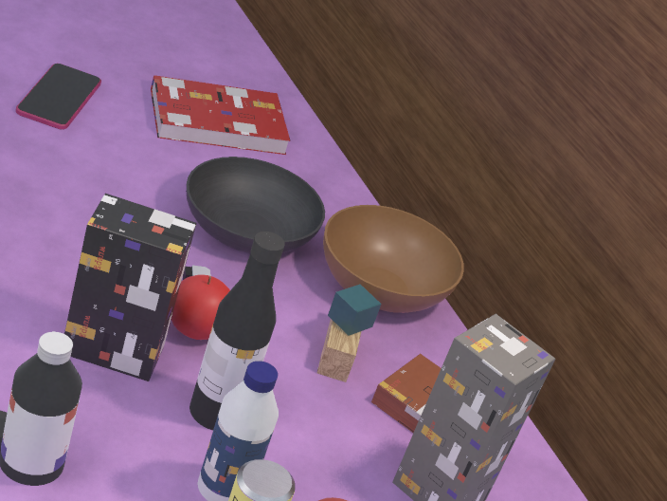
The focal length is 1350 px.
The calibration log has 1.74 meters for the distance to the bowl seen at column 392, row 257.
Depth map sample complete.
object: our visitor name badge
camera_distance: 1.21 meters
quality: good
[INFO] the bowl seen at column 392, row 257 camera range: 1.74 meters
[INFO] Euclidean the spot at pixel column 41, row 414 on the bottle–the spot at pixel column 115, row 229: 0.21 meters
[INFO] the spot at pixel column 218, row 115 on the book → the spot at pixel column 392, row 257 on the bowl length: 0.33 meters
